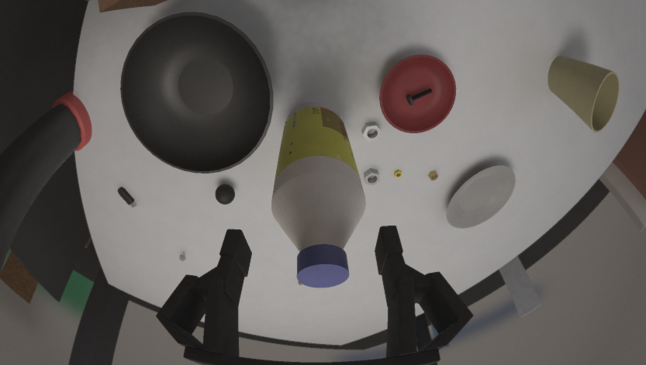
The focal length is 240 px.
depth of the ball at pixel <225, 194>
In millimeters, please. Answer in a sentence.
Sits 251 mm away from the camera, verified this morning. No need to estimate: it's 251 mm.
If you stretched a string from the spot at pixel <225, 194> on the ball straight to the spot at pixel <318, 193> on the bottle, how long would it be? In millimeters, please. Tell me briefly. Straight line: 166 mm.
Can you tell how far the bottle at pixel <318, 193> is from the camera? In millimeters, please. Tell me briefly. 125 mm from the camera.
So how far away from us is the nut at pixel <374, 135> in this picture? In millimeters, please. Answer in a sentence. It's 233 mm away.
